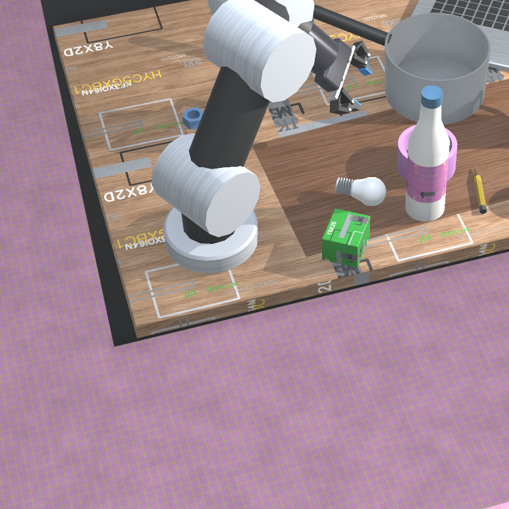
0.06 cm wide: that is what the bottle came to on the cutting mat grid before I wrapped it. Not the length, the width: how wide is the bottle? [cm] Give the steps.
0.06 cm can't be right, so I'll go by the picture.
Distance ≈ 195.2 cm
Edges: (408, 152), (448, 154)
Span in the image = √((448 - 408)² + (154 - 152)²) = 40 px
Focal length ≈ 1350 px
Real span = distance · span in the image / focal length = 195.2 · 40 / 1350 = 5.8 cm
